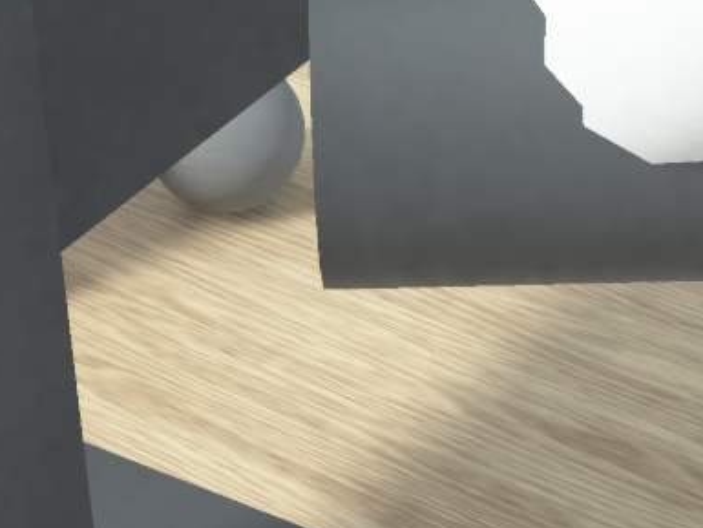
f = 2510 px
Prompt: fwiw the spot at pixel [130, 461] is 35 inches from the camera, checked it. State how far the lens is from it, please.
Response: 35 inches

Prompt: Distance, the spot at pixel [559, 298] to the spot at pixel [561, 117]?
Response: 14.6 inches

